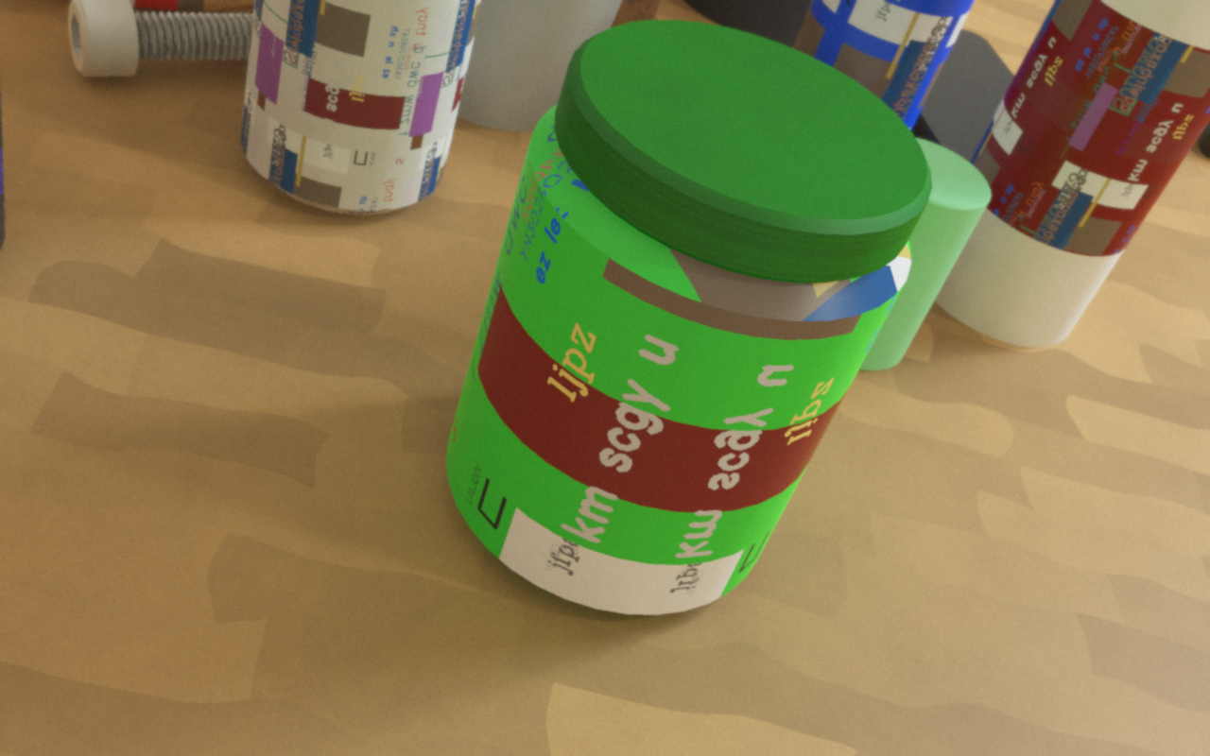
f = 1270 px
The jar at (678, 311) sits 0.239 meters from the camera.
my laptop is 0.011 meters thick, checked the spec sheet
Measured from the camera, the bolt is 0.409 meters away.
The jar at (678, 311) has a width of 0.08 meters.
